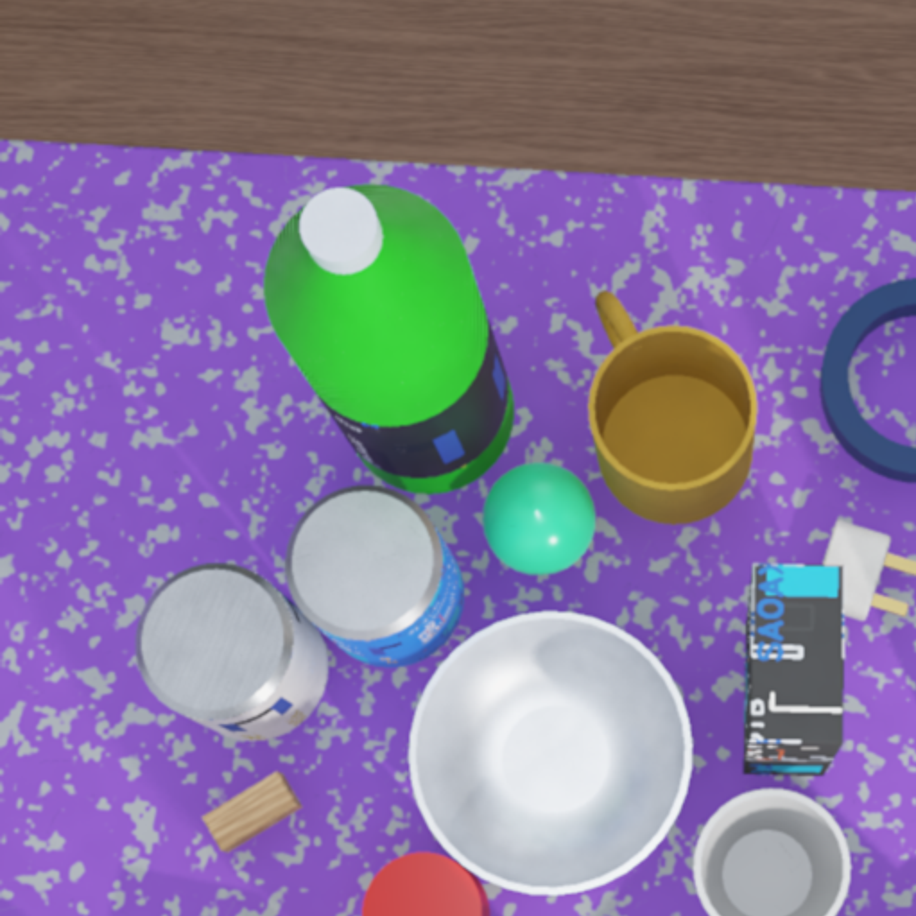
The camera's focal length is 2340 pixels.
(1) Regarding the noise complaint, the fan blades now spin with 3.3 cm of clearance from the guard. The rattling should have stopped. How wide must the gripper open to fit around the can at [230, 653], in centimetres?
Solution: 7.3 cm
